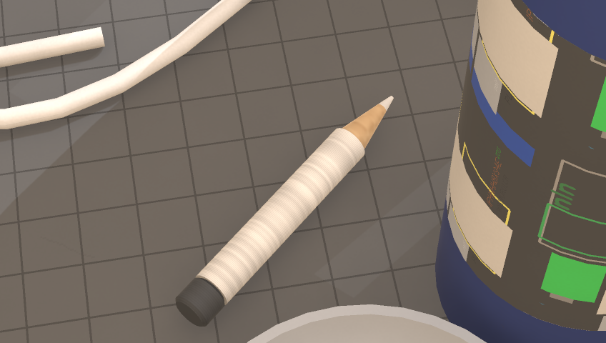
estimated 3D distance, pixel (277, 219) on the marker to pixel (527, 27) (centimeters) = 14.7
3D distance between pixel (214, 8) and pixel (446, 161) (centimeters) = 9.4
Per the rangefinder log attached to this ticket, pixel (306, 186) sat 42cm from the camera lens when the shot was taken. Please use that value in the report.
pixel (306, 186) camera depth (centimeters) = 42
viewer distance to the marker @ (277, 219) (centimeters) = 41.4
